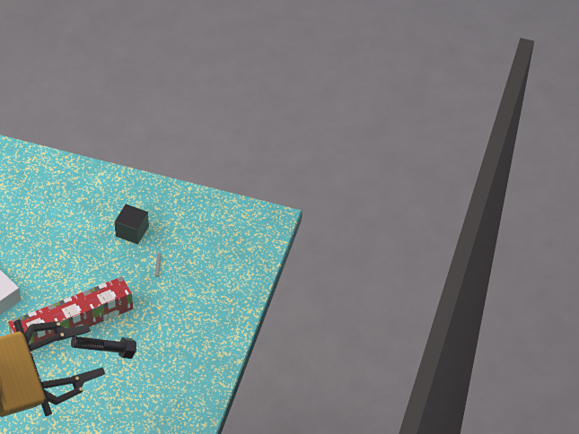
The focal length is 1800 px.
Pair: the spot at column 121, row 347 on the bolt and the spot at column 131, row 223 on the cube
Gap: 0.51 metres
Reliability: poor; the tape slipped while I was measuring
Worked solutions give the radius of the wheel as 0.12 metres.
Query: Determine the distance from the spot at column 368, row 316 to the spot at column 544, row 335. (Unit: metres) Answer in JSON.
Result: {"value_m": 0.38}
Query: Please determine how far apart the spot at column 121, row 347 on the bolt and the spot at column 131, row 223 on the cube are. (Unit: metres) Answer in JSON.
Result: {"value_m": 0.46}
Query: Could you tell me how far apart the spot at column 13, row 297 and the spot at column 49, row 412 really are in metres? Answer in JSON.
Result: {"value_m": 0.48}
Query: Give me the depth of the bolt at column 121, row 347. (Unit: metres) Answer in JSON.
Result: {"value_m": 2.4}
